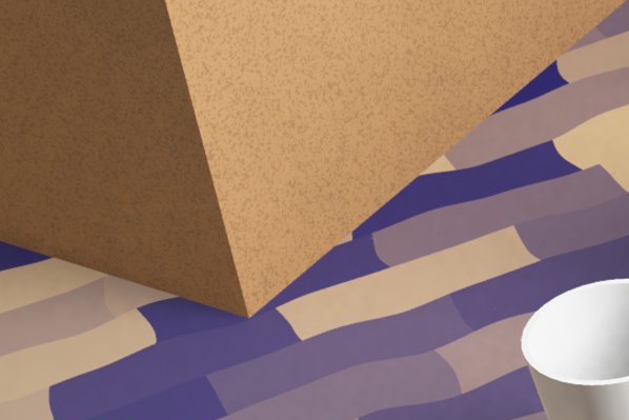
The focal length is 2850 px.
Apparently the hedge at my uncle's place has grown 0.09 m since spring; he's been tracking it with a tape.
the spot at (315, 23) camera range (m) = 1.48
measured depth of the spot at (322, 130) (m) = 1.5
